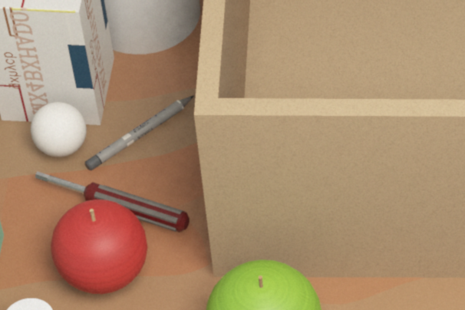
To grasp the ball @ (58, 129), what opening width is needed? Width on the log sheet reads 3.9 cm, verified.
3.9 cm
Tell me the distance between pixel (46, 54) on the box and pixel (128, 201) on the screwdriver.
About 11.9 cm
